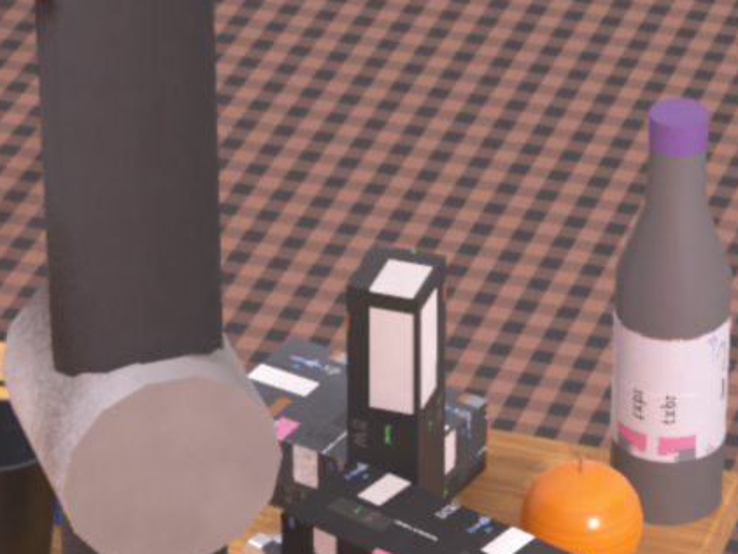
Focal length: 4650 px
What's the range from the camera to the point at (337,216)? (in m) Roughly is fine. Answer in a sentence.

Measured from the camera, the point at (337,216) is 4.4 m away.

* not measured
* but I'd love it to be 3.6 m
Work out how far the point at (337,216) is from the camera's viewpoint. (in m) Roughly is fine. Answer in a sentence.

Along the camera's viewing axis, the point at (337,216) is 4.4 m out.

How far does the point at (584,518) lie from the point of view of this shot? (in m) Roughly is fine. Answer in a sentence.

The camera sees the point at (584,518) at a depth of 2.4 m.

